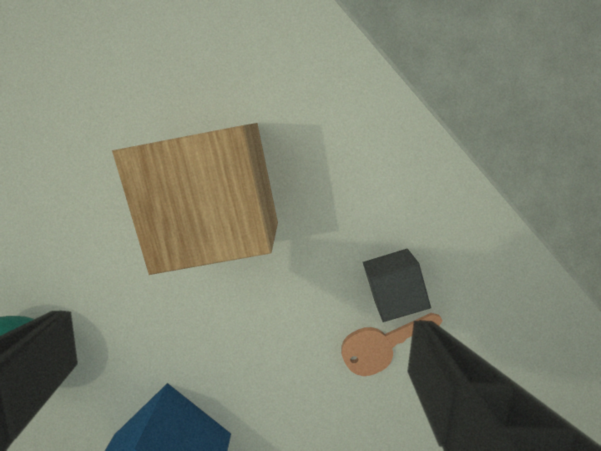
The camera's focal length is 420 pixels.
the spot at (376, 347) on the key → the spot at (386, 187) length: 7.6cm
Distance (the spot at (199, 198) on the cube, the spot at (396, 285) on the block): 8.6cm
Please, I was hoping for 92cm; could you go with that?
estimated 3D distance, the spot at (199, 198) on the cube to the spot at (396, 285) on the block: 8.6cm
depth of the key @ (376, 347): 19.8cm
